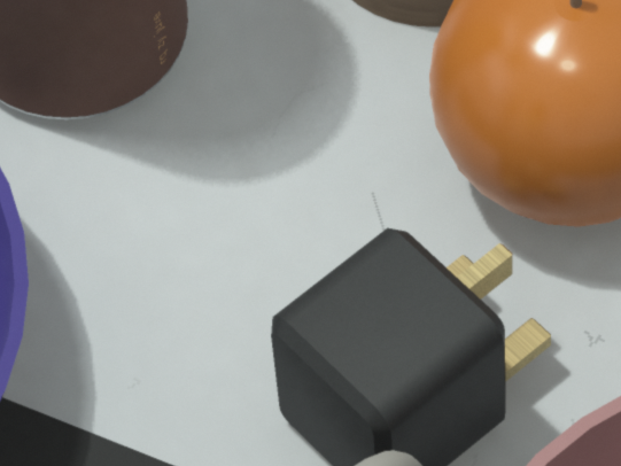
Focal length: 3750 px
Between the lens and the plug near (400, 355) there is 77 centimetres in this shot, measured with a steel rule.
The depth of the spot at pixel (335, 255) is 83 centimetres.
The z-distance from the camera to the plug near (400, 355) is 77 centimetres.
